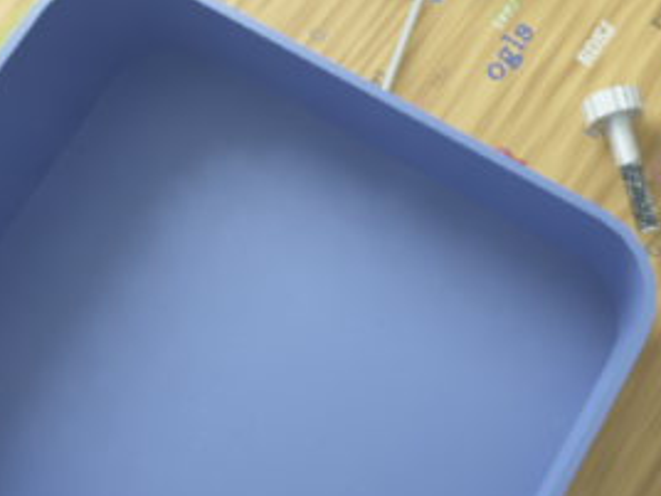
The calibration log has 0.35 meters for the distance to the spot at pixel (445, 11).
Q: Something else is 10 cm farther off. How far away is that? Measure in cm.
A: 45 cm
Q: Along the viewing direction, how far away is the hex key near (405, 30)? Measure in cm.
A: 34.7 cm
